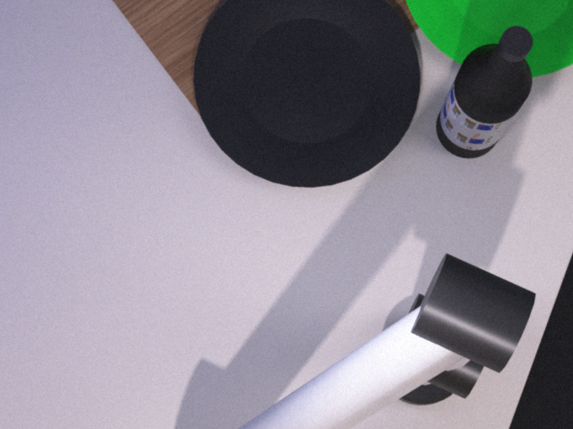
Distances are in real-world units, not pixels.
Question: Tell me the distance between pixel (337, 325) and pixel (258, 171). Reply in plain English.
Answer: The vector from pixel (337, 325) to pixel (258, 171) has a length of 19.9 cm.

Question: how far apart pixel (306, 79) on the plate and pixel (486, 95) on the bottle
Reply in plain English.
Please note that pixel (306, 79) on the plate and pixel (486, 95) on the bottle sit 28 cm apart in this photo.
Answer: In the real scene, pixel (306, 79) on the plate and pixel (486, 95) on the bottle are separated by 28 cm, point to point.

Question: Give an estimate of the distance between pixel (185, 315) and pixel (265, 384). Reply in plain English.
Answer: The straight-line distance between pixel (185, 315) and pixel (265, 384) is 12 cm.

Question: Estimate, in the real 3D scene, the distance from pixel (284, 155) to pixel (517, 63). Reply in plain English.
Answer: Measured in 3D, the distance from pixel (284, 155) to pixel (517, 63) is 34.4 cm.

